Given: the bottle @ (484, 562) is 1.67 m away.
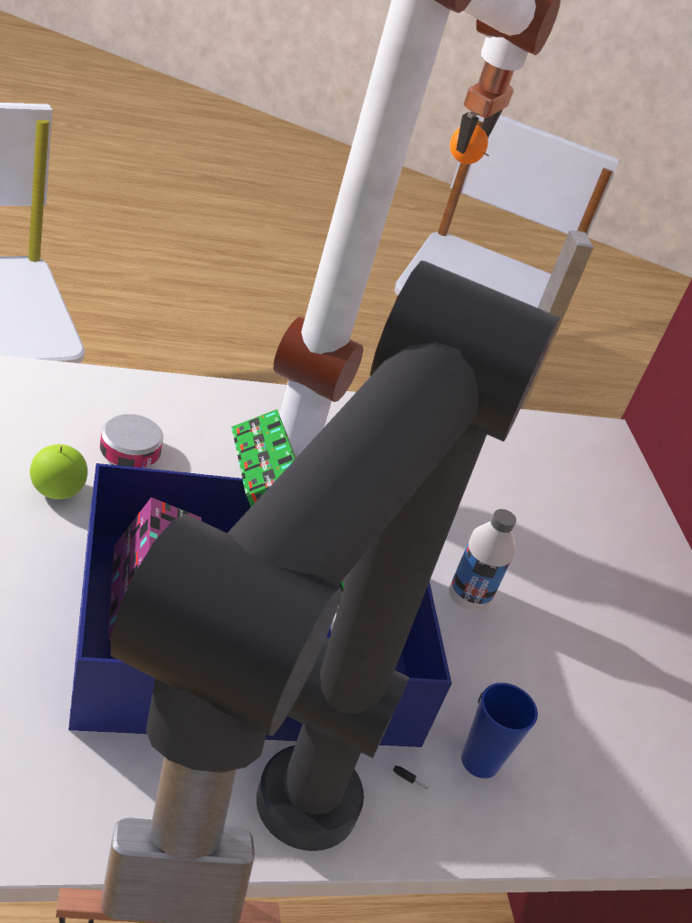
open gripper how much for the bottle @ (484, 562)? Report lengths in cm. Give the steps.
Distance = 167.0 cm (your figure)
Edges: (465, 549), (507, 569)
Apparent span = sqrt((507 - 465)**2 + (569 - 549)**2) = 47 px
Focal length ~ 1100 px
True span = distance * apparent span / focal length = 167.0 * 47 / 1100 = 7.1 cm
